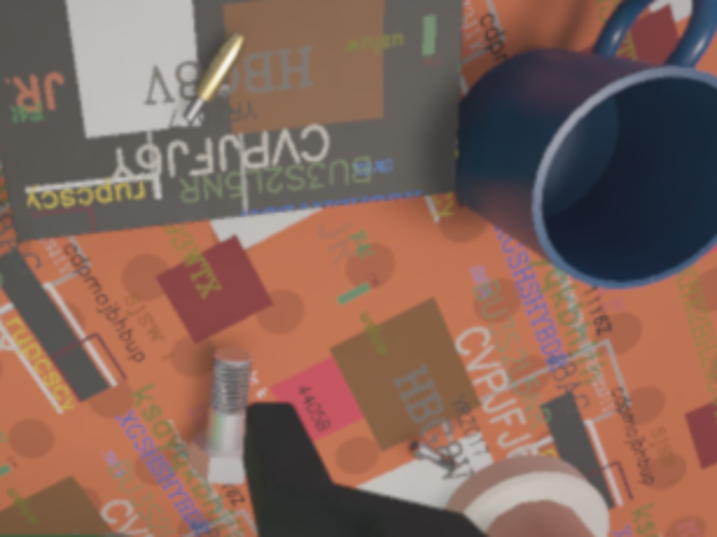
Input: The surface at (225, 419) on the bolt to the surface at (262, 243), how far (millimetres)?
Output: That's roughly 90 mm.
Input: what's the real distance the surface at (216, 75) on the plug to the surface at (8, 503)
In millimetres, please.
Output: Somewhere around 261 mm.
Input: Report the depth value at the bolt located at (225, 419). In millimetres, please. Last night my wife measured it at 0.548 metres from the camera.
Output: 548 mm.
